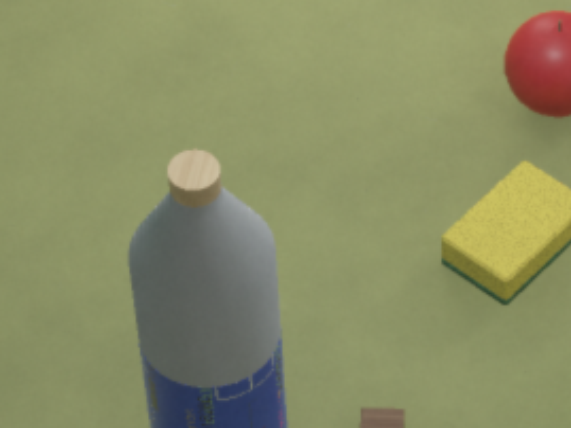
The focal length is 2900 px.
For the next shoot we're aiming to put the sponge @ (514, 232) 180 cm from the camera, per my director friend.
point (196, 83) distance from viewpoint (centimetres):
213
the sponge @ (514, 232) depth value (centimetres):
200
